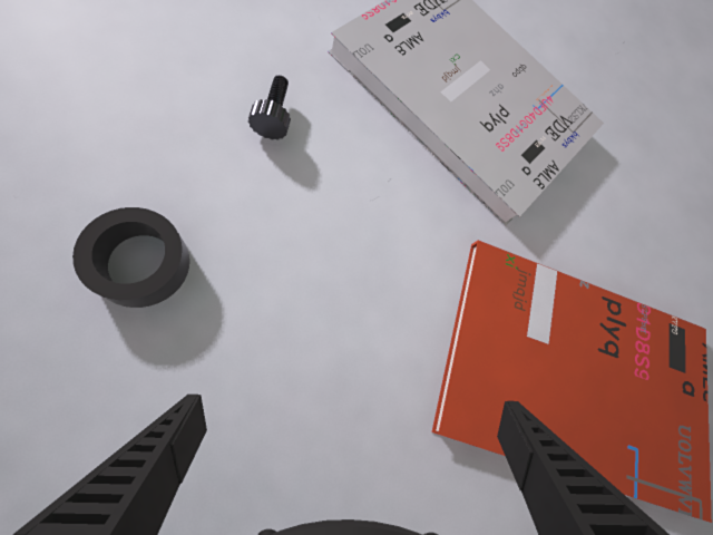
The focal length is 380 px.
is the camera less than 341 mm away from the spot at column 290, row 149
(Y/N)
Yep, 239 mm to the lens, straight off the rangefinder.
Y
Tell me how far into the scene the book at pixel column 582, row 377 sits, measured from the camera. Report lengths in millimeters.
226
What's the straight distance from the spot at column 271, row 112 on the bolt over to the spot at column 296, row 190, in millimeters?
46
